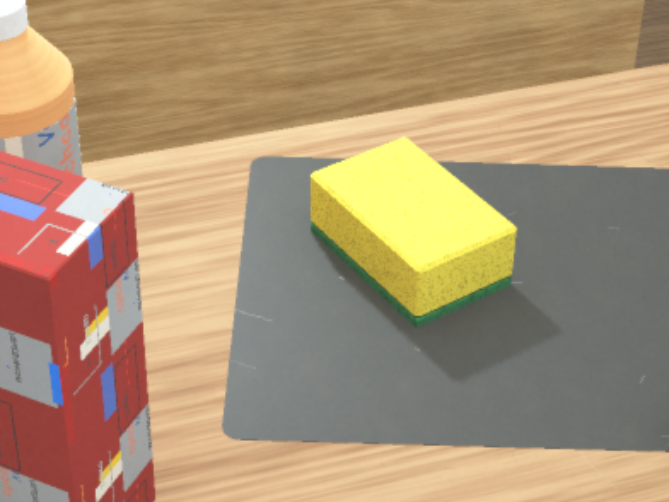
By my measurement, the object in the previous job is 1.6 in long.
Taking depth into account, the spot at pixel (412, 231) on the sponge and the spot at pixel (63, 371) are 9.9 in apart.
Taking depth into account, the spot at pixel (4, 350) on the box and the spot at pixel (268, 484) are 6.5 in apart.
